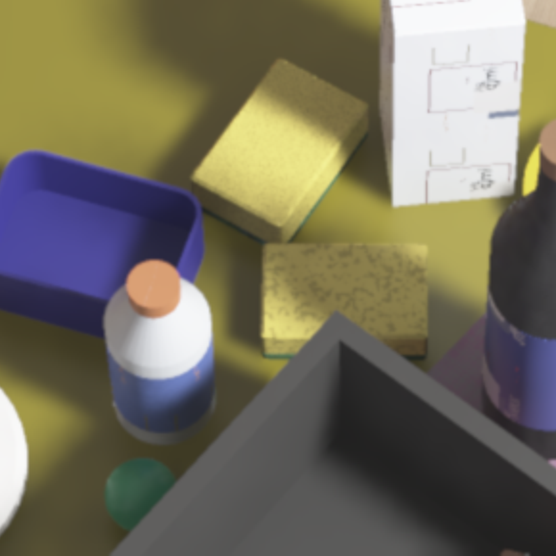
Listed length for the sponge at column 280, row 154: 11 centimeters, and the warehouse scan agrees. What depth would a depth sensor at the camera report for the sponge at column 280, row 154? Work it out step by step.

Actual size ≈ 11.0 cm (from the question)
Opposite edges: (229, 224), (330, 84)
Size in the image = √((330 - 229)² + (224 - 84)²) = 173 px
Focal length ≈ 3870 px
Distance from the camera = focal length × actual size / size in the image = 3870 × 11.0 / 173 = 246.1 cm
